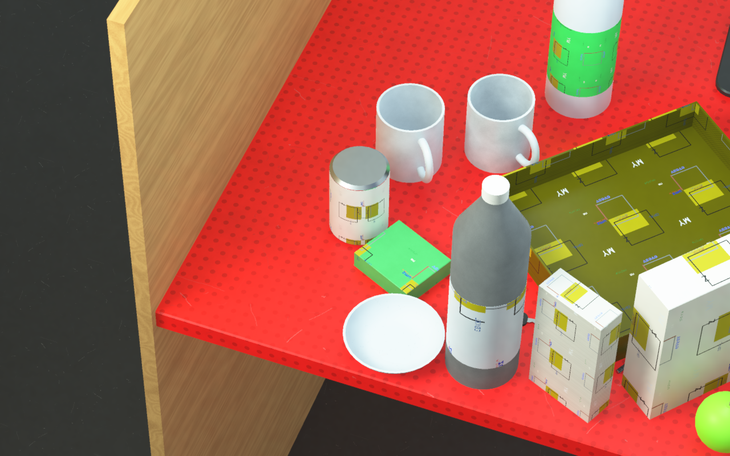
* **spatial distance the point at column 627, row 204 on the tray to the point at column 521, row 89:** 20 centimeters.
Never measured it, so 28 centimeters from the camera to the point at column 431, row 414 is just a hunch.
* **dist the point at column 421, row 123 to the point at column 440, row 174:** 7 centimeters.
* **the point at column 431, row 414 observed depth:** 367 centimeters.
